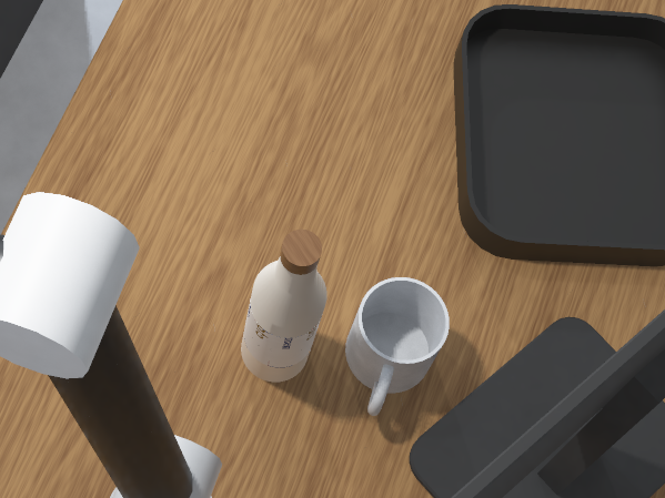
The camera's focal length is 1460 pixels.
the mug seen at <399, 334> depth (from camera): 1315 millimetres
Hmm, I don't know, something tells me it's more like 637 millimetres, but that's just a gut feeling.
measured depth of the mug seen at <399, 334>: 1315 millimetres
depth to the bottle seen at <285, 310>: 1145 millimetres
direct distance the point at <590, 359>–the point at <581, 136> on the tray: 231 millimetres
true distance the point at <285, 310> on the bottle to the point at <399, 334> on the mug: 197 millimetres
